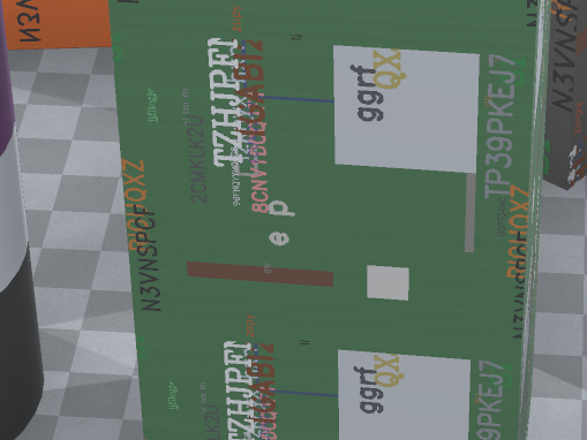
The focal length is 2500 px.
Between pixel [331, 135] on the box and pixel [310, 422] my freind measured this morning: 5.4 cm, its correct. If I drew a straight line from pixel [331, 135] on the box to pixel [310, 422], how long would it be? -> 5.4 cm
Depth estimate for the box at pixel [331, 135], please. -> 33.8 cm
